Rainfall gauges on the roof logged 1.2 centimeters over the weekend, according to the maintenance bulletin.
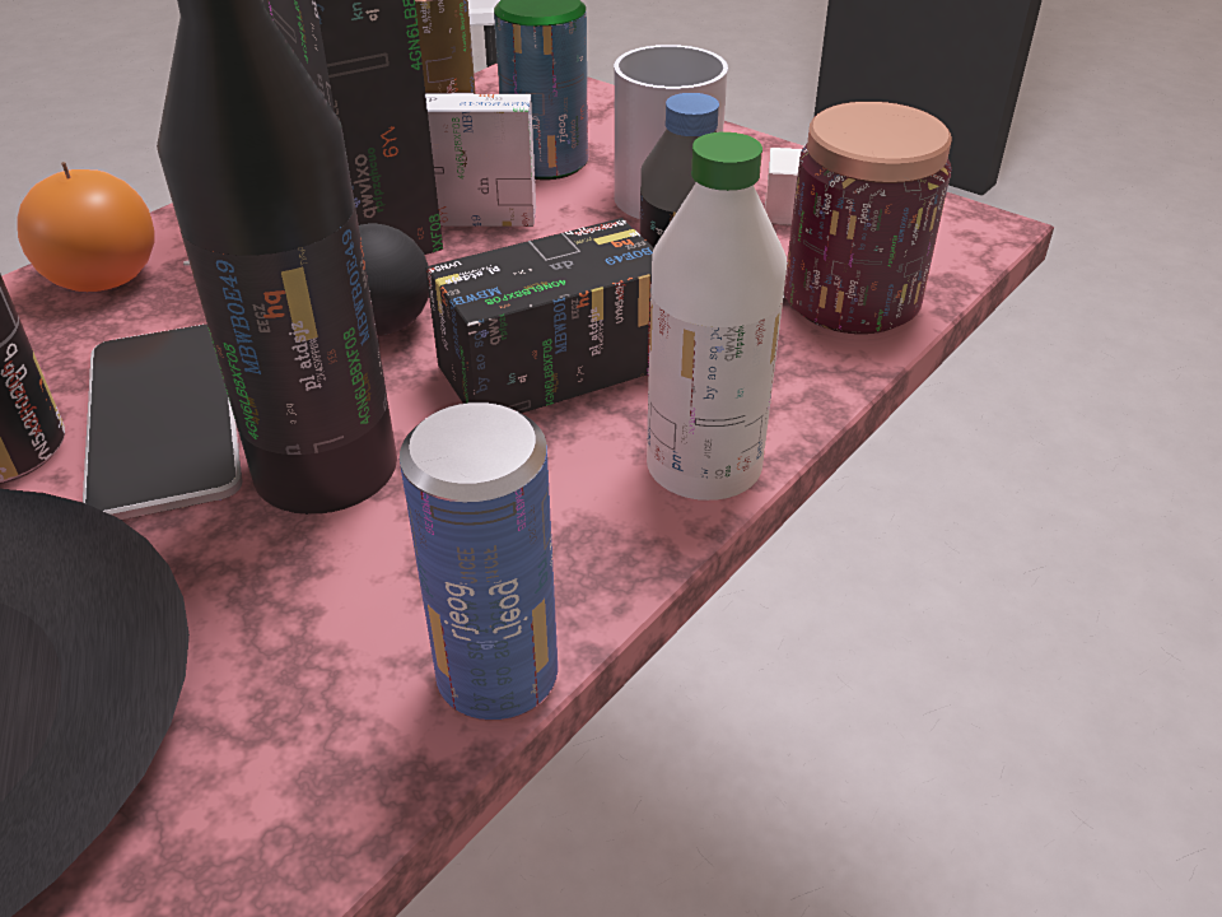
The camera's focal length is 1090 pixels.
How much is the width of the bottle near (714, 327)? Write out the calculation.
Distance ≈ 50.9 cm
Endpoints: (651, 313), (779, 318)
Apparent span = √((779 - 651)² + (318 - 313)²) = 128 px
Real span = distance × apparent span / focal length = 50.9 × 128 / 1090 = 6.0 cm
